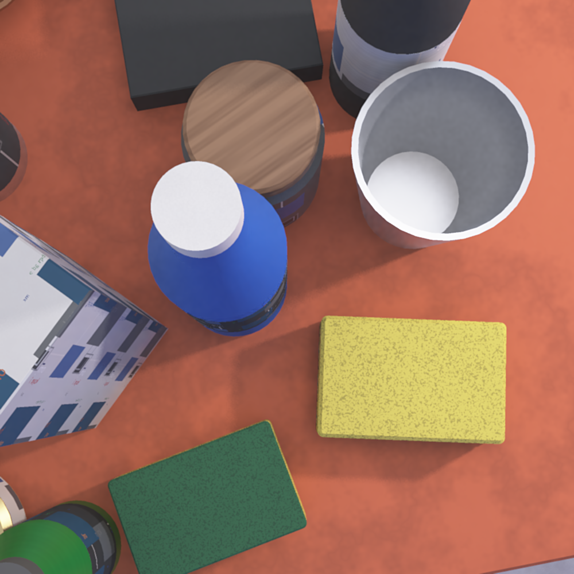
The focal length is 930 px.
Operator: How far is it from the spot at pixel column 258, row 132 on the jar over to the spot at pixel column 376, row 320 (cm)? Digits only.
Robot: 12.6
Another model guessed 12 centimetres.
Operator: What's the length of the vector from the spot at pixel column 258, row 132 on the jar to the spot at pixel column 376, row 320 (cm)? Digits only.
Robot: 12.6
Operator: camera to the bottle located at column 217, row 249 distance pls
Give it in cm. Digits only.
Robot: 31.3
